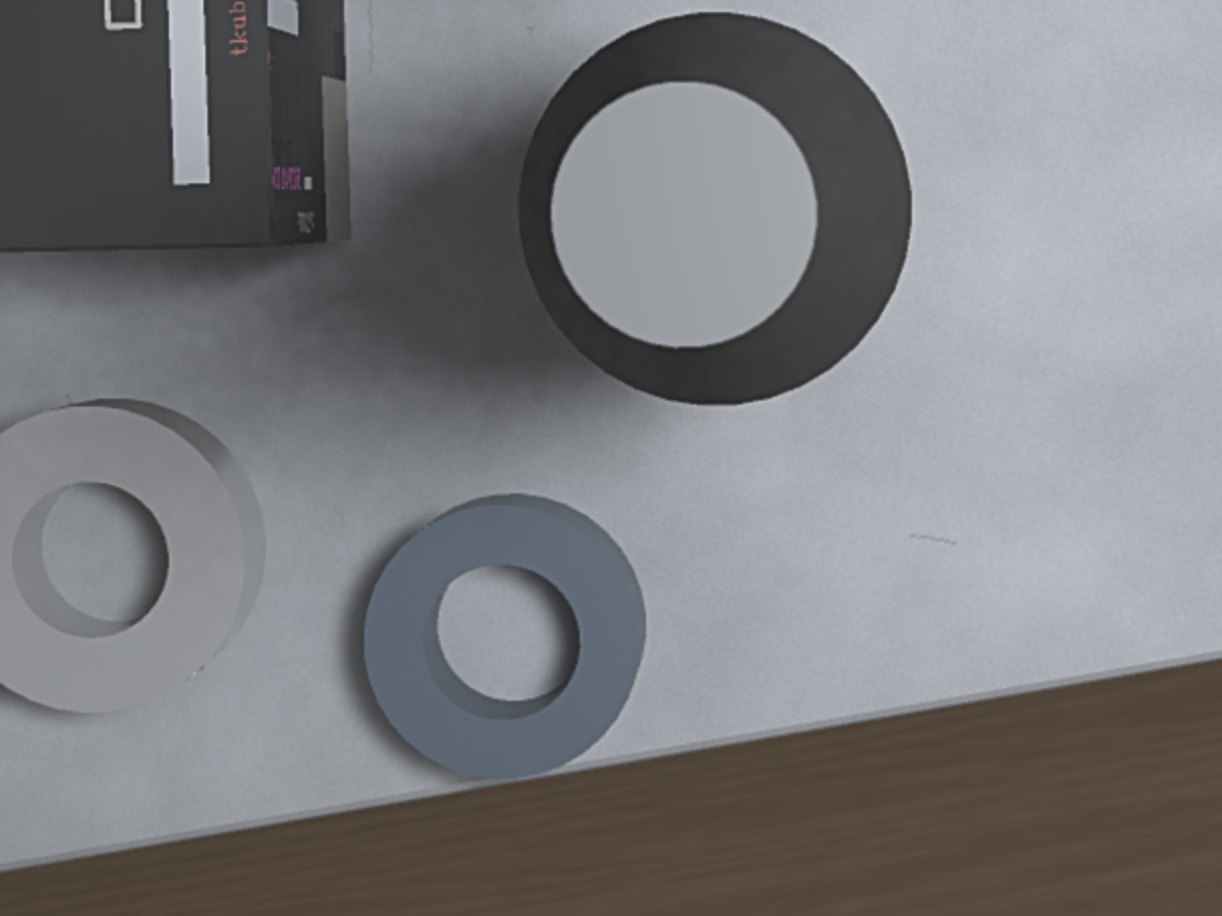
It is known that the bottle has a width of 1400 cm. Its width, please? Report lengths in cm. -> Roughly 5.8 cm. The 1400 cm figure must have the wrong number or unit.
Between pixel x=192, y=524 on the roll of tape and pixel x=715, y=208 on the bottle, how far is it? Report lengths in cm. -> 25 cm
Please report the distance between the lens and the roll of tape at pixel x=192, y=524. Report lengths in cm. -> 48.5 cm
